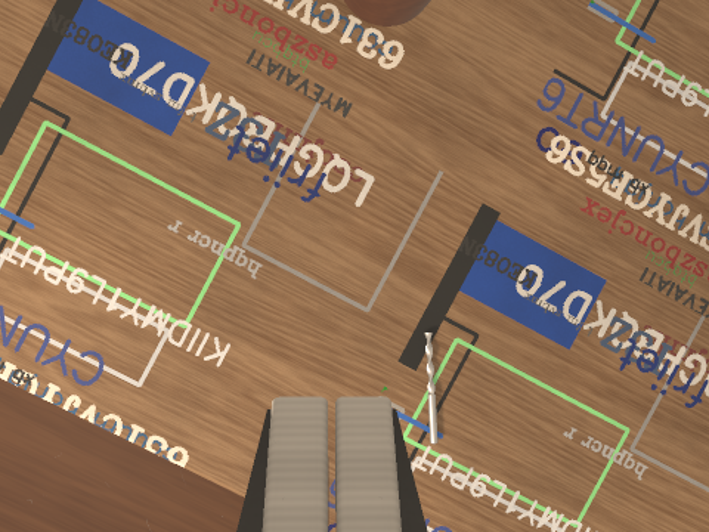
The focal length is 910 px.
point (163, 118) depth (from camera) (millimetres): 378
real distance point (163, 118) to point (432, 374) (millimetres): 157
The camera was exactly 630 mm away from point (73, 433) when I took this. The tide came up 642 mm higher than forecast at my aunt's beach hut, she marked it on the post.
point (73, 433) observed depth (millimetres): 630
